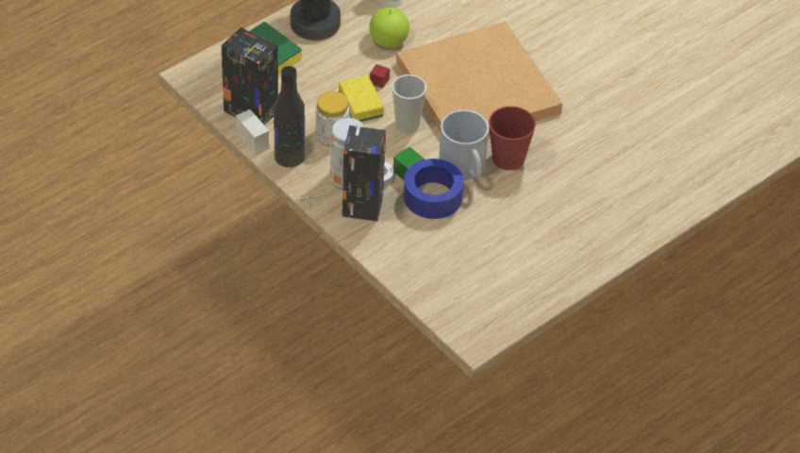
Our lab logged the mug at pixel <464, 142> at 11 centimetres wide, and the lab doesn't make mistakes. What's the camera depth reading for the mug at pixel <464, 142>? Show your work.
True size ≈ 11.0 cm, as given
Opposite edges: (439, 143), (486, 146)
Apparent size = sqrt((486 - 439)^2 + (146 - 143)^2) = 47 px
Focal length ≈ 2180 px
Distance from the camera = focal length * true size / apparent size = 2180 * 11.0 / 47 = 510.2 cm
